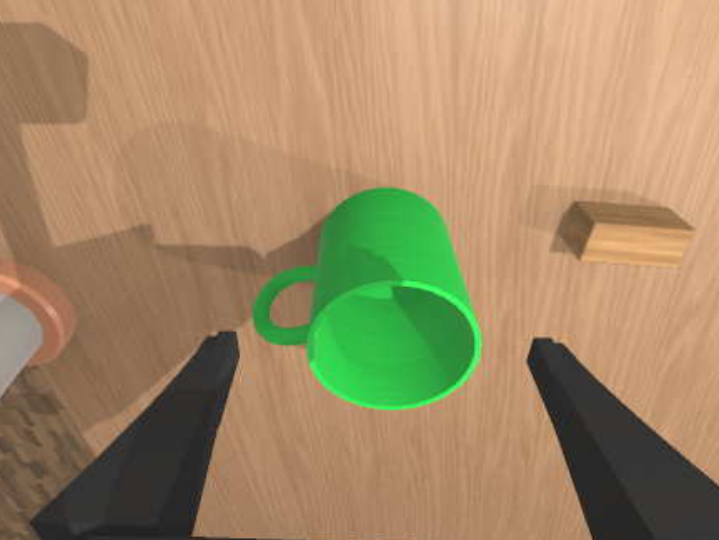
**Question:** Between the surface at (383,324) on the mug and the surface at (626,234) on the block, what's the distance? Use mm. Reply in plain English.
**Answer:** About 154 mm apart.

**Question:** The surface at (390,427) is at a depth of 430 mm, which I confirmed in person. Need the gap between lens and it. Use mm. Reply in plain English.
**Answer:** The camera is 430 mm from the surface at (390,427).

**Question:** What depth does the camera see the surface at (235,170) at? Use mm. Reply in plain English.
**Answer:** The camera is 295 mm from the surface at (235,170).

